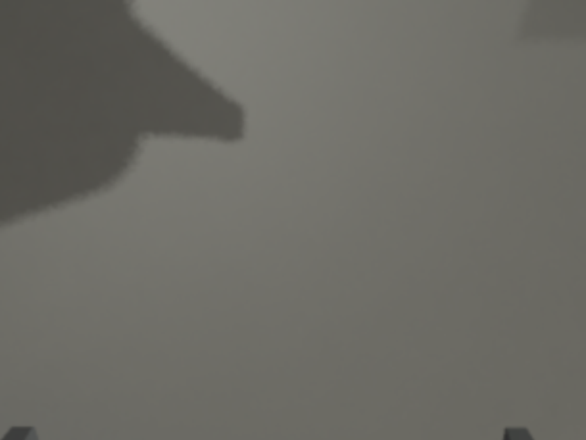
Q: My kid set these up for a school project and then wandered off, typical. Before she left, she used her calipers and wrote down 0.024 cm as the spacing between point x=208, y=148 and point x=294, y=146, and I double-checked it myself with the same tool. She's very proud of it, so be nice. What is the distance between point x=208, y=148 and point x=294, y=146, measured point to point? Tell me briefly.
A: That 0.024 cm doesn't fit this picture. I'd estimate 0.024 metres.
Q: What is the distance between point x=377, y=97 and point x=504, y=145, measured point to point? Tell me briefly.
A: Straight line: 0.054 metres.
